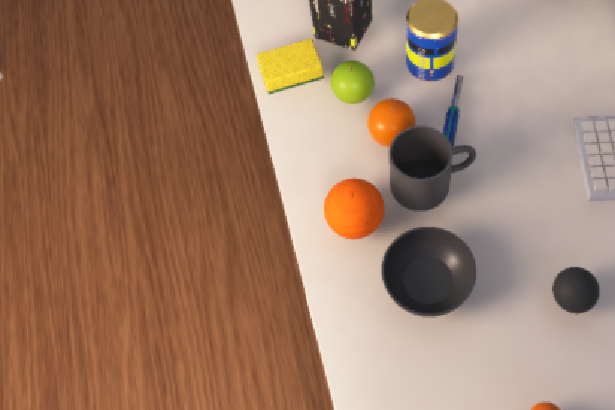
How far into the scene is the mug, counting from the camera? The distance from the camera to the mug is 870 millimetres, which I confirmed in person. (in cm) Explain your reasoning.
Distance = 87.0 cm (from the question)
There's nothing to calculate: the depth is 87.0 cm.
